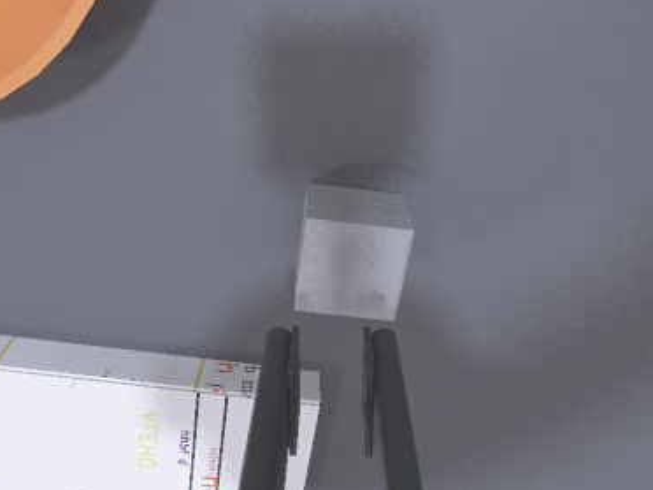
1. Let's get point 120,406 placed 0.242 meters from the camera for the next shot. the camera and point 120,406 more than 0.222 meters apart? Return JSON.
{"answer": false}
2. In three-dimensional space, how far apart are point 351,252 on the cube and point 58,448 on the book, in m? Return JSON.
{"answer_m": 0.122}
